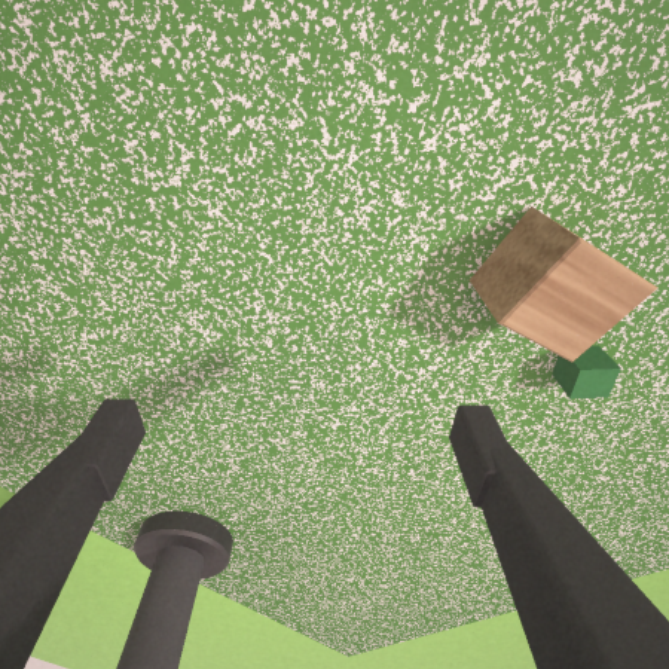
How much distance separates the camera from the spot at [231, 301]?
23 cm.
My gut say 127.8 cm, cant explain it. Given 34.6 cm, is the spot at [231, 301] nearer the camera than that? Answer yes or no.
Yes.
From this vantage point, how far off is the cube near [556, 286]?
17.4 cm.
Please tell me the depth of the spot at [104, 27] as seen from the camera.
15.5 cm.
